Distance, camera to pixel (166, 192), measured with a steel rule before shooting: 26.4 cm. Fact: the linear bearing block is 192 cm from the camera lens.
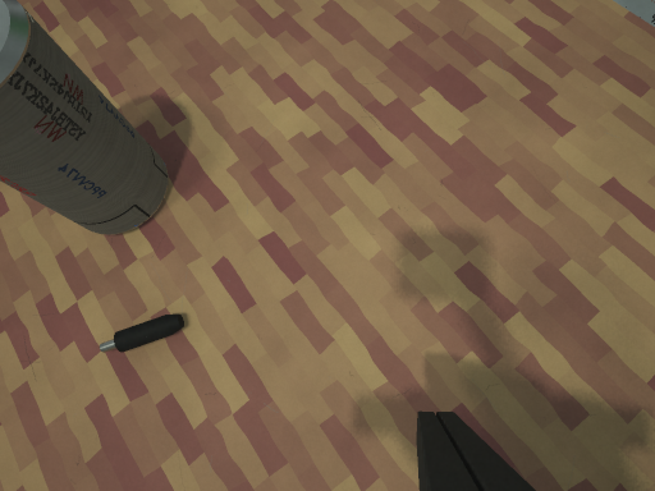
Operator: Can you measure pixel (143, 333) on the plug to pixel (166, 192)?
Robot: Approximately 9.3 cm
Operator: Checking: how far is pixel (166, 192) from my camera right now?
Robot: 26.4 cm
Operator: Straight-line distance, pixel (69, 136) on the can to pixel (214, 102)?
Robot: Approximately 12 cm
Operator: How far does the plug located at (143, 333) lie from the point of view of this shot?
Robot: Approximately 22.2 cm
